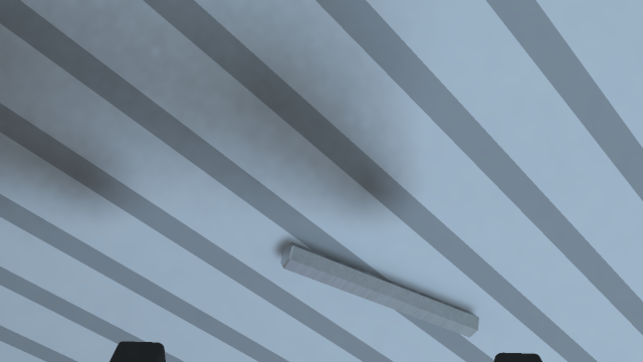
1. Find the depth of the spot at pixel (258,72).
about 5.6 inches
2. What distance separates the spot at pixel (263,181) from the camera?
about 6.4 inches
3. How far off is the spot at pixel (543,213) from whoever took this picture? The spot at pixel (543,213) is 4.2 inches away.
4.2 inches
